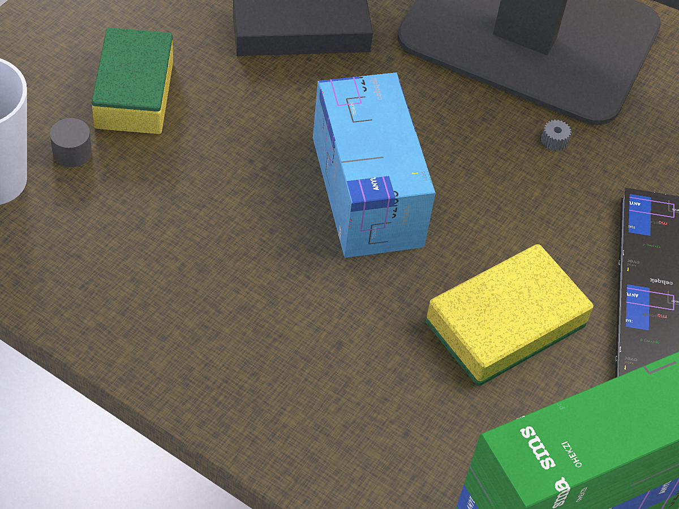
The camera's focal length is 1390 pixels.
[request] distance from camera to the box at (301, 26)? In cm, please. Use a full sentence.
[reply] The box at (301, 26) is at a depth of 127.2 cm.
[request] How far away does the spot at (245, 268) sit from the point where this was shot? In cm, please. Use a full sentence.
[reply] The camera is separated from the spot at (245, 268) by 114.1 cm.
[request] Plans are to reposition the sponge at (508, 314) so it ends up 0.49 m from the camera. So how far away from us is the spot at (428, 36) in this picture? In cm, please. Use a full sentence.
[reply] The distance between the lens and the spot at (428, 36) is 130 cm.
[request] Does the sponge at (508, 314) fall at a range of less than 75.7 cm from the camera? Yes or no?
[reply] no
